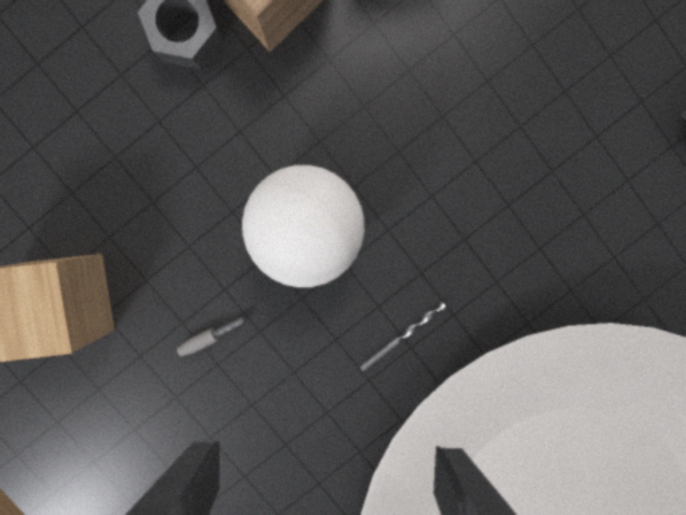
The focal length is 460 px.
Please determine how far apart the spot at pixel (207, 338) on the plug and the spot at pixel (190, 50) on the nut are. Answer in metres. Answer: 0.14 m
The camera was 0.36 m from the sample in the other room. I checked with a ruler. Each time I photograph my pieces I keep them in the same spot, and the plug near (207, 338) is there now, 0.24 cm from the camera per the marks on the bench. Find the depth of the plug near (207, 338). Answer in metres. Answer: That 0.24 cm doesn't fit this picture. I'd estimate 0.24 m.
